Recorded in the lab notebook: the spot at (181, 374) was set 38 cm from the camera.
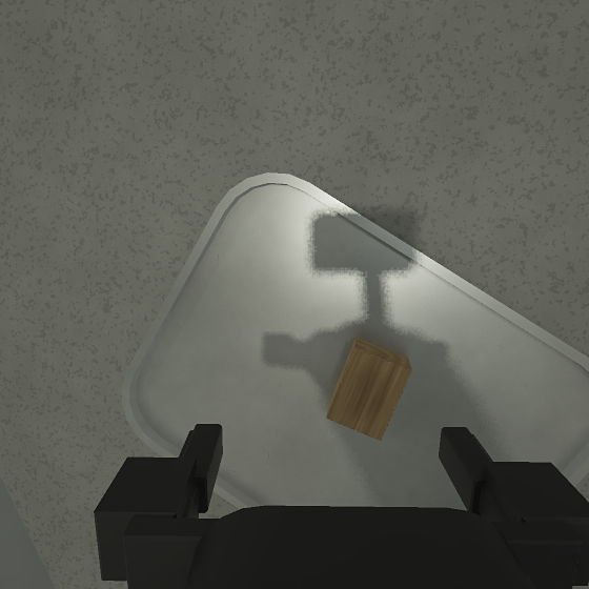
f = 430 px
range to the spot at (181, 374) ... 38 cm
